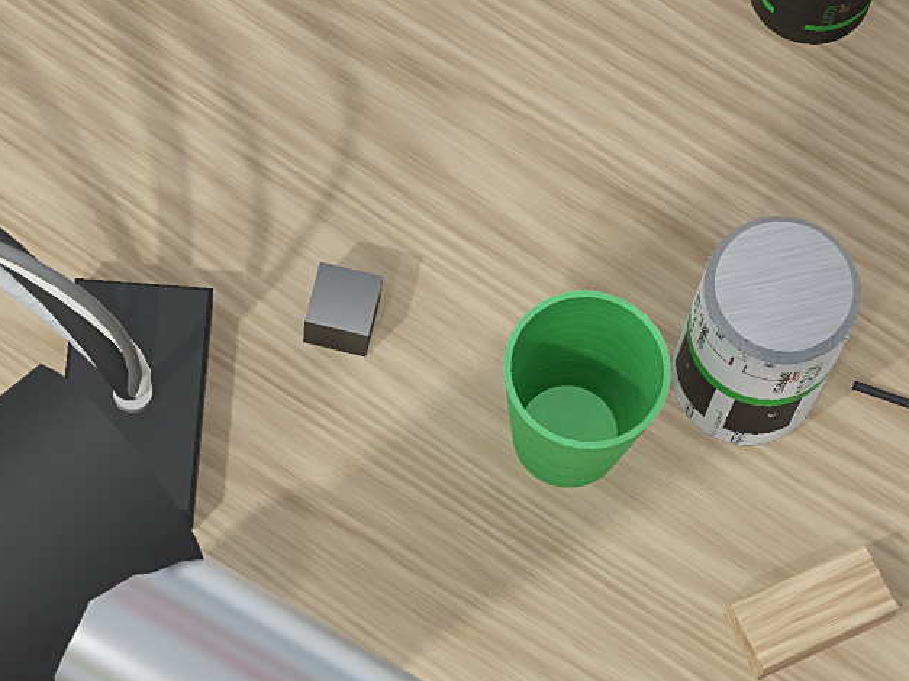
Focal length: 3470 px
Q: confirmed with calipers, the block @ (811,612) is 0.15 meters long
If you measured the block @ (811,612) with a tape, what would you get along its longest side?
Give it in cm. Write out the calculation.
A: Real size = 15.0 cm, as given
So the length is 15.0 cm.
